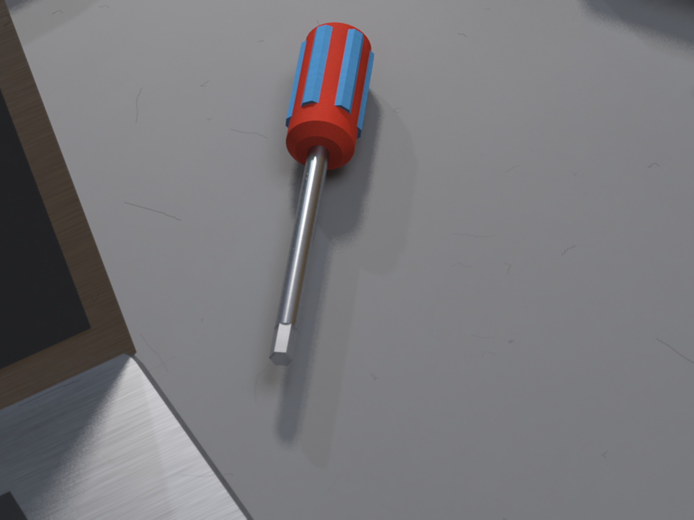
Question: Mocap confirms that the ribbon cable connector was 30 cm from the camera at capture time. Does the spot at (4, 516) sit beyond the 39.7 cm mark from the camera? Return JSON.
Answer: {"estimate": true}

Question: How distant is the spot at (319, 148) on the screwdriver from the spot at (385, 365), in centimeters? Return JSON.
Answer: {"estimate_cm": 7}

